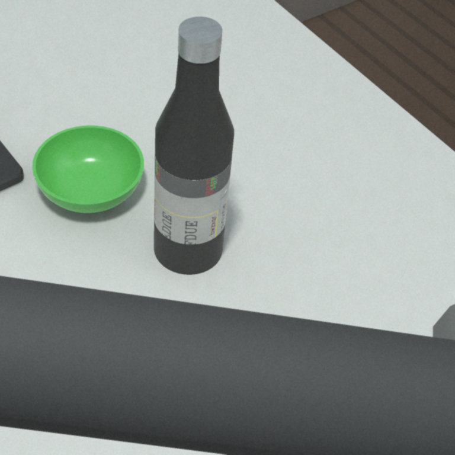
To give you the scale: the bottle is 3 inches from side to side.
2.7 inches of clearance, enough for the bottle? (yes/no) no
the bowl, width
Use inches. 5.1
